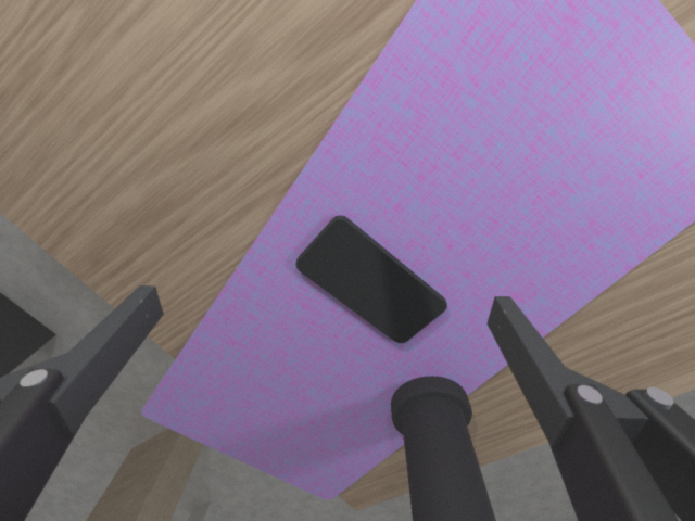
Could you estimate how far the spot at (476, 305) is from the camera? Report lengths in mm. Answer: The range from the camera to the spot at (476, 305) is 343 mm.
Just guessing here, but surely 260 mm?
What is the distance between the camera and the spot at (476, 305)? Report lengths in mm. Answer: The distance between the lens and the spot at (476, 305) is 343 mm.
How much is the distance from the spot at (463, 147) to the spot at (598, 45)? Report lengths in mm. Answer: Straight-line distance, the spot at (463, 147) to the spot at (598, 45): 108 mm.
